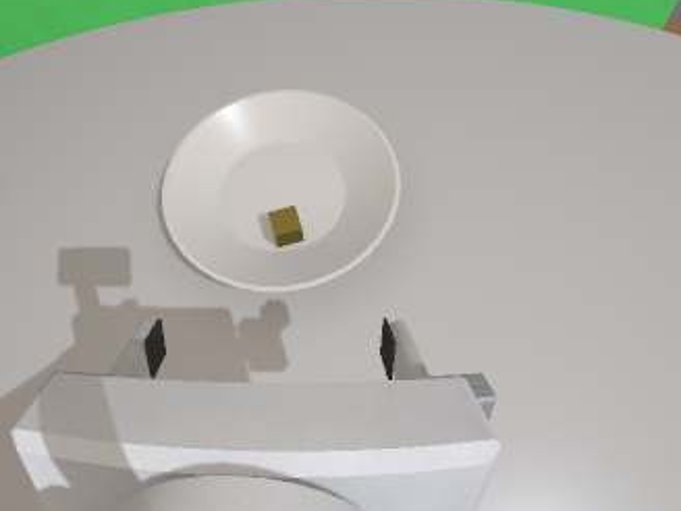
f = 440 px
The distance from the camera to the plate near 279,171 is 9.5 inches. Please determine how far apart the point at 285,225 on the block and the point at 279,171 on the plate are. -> 1.7 inches
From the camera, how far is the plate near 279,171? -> 9.5 inches
